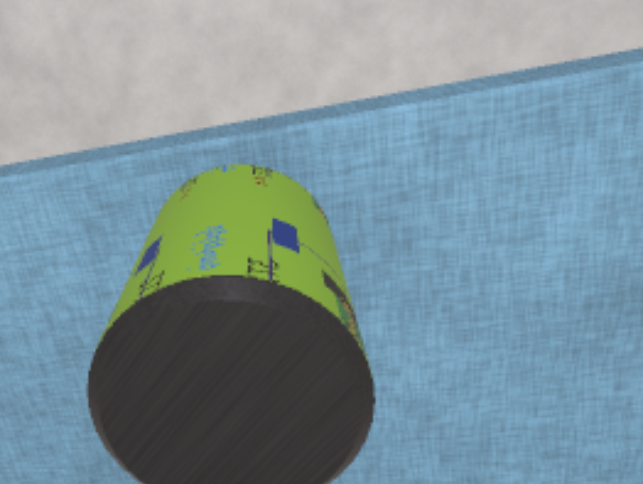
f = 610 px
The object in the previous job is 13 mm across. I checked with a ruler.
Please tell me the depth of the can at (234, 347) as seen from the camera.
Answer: 141 mm.
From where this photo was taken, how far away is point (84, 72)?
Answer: 870 mm.
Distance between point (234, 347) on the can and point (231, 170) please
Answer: 98 mm.
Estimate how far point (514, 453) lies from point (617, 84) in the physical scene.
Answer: 164 mm.
